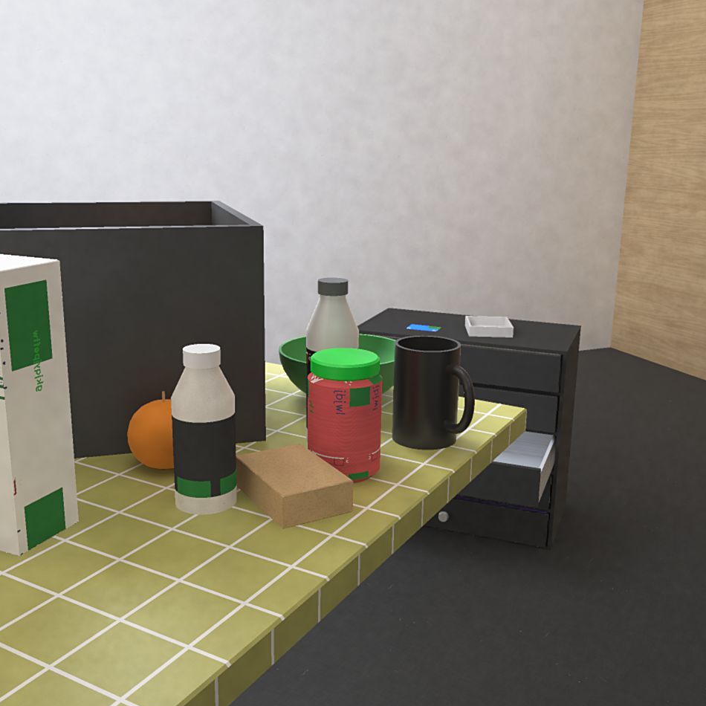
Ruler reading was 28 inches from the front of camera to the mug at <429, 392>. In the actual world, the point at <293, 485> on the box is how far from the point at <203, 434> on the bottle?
2.9 inches
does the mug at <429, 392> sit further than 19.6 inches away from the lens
yes
